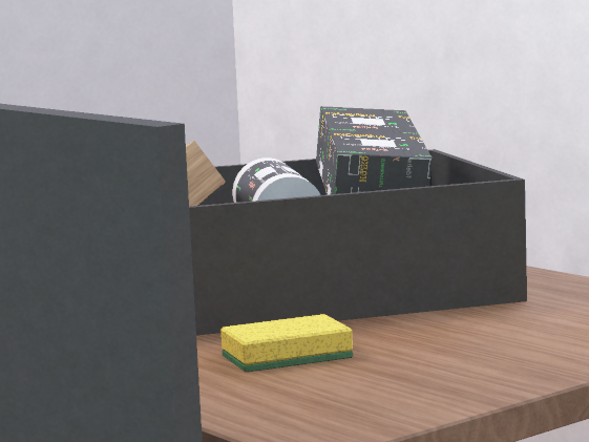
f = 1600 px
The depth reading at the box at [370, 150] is 5.1ft.
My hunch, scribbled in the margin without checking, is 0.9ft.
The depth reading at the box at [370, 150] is 5.1ft.
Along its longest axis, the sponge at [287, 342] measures 0.4ft.
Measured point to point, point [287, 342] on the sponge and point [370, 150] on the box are 0.9ft apart.
